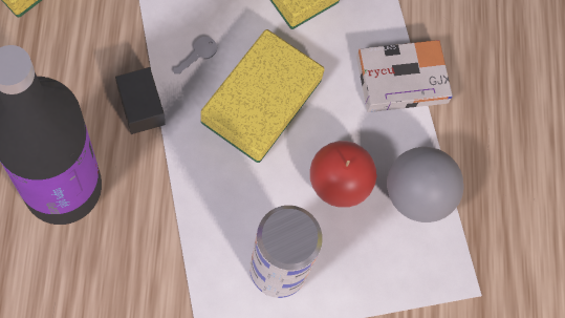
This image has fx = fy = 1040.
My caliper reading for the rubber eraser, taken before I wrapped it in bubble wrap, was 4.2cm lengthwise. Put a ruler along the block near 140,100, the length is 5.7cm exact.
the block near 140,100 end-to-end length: 5.7cm
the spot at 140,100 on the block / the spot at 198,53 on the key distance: 8.7cm
